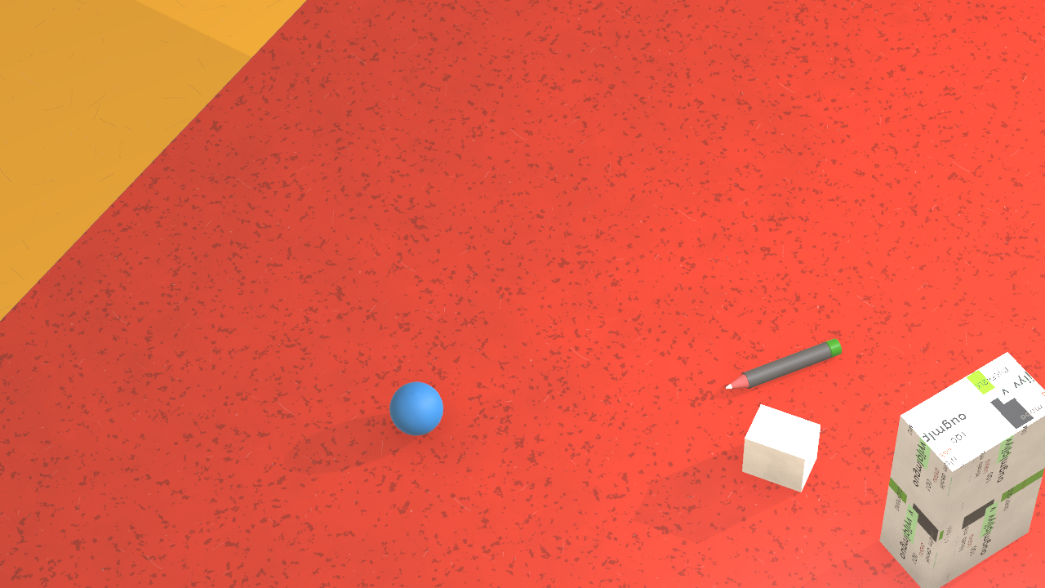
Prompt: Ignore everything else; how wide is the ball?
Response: 0.04 m

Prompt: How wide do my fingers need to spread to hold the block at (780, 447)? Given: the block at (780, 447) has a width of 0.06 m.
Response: 0.06 m

